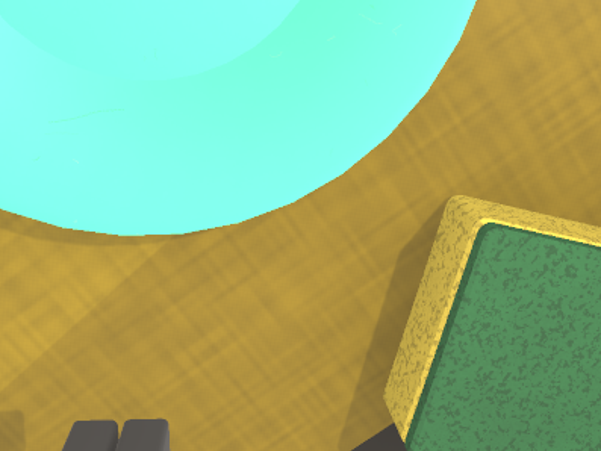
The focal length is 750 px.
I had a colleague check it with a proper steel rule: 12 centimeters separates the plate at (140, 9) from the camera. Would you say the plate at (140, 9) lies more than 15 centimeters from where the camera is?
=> no
